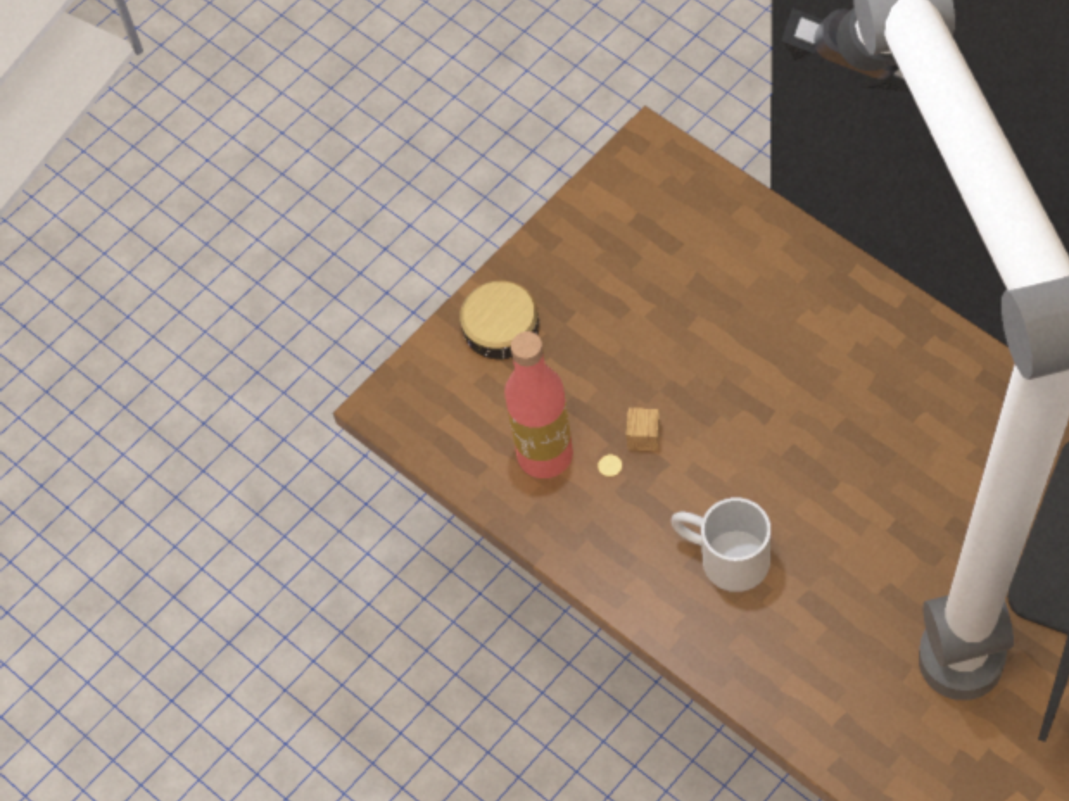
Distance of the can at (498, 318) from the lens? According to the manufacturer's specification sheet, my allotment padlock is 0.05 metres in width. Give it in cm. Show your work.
Actual span ~ 8.4 cm
Opposite edges: (462, 327), (538, 312)
Span in pixels = sqrt((538 - 462)**2 + (327 - 312)**2) = 77 px
Focal length ~ 2350 px
Depth = focal length * actual span / span in pixels = 2350 * 8.4 / 77 = 256.4 cm
